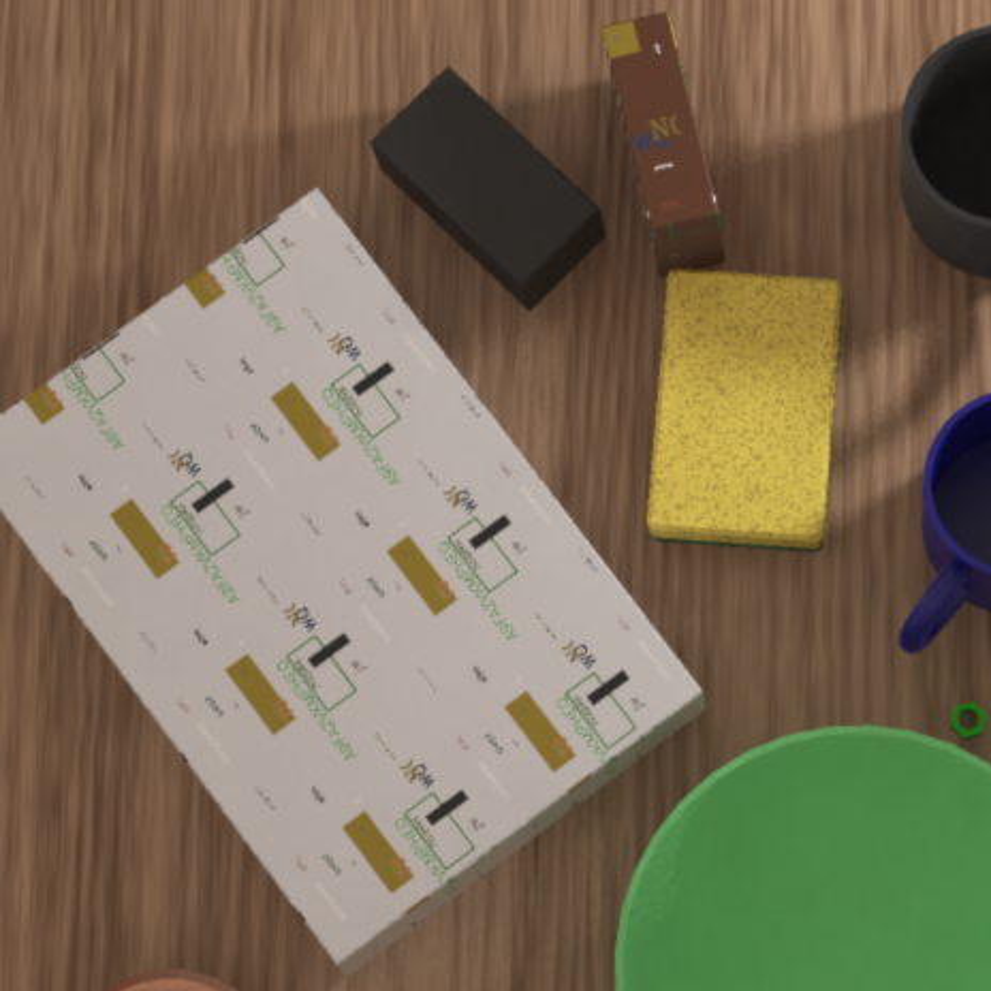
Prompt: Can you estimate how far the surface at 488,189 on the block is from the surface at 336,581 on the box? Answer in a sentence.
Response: The vector from the surface at 336,581 on the box to the surface at 488,189 on the block has a length of 17 cm.

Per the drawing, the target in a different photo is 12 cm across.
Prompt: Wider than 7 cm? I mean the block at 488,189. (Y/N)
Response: N

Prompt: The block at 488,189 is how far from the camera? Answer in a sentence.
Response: Measured from the camera, the block at 488,189 is 183 cm away.

